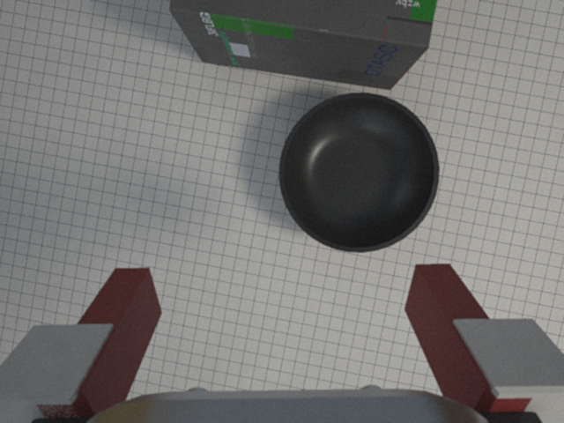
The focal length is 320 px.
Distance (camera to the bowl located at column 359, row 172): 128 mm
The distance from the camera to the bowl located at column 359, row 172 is 128 mm.
